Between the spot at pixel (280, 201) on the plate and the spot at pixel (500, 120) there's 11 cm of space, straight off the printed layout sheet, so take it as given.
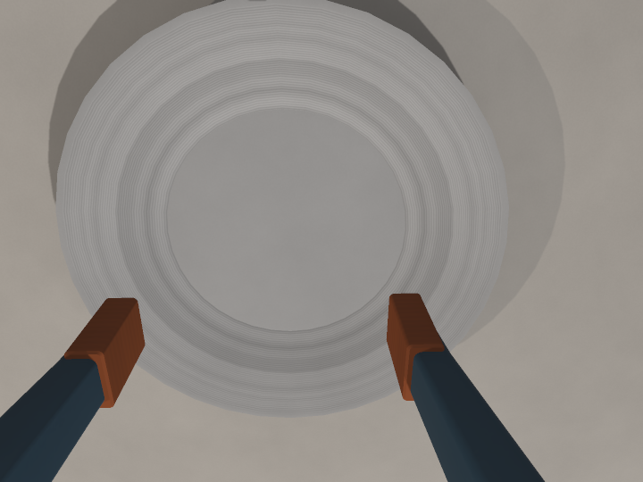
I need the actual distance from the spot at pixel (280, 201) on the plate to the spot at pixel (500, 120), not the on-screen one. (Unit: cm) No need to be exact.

11 cm

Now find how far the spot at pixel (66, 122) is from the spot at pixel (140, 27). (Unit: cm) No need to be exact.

about 6 cm

